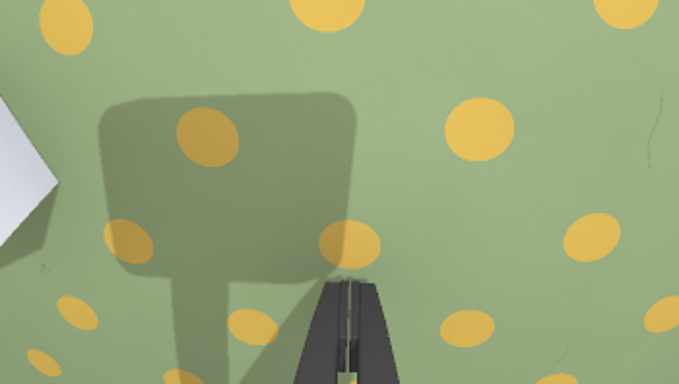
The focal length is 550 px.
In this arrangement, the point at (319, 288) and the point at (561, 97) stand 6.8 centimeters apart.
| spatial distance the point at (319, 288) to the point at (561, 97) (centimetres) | 6.8 |
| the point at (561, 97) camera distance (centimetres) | 9.5 |
